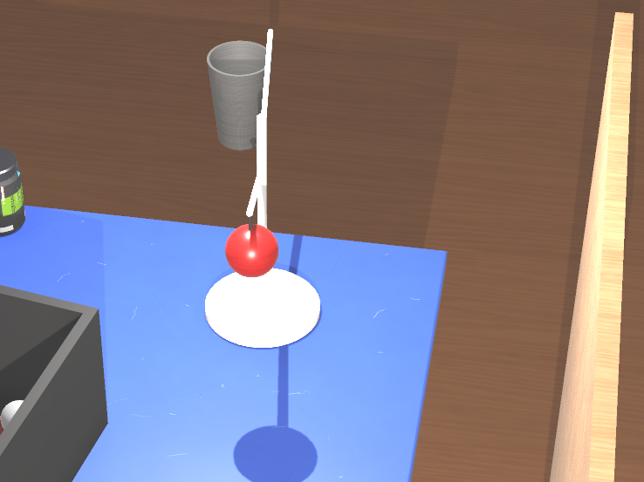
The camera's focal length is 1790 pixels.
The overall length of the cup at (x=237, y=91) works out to 0.13 m.
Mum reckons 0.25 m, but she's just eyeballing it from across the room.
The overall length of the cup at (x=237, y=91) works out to 0.13 m.
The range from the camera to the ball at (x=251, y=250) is 1.85 m.
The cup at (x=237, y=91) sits 2.08 m from the camera.
